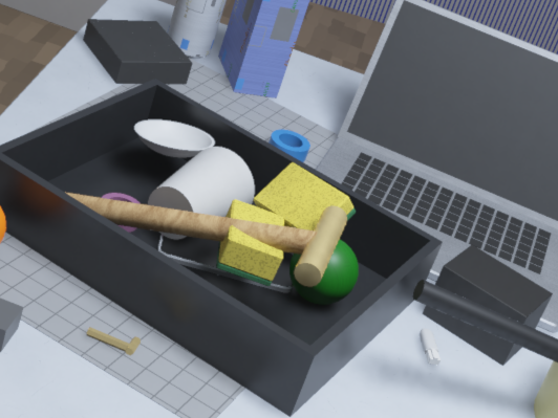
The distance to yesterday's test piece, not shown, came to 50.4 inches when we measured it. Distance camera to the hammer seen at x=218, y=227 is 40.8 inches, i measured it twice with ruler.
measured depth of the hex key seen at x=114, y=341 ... 38.6 inches
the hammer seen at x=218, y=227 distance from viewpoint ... 40.8 inches
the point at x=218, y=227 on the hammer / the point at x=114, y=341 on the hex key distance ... 5 inches
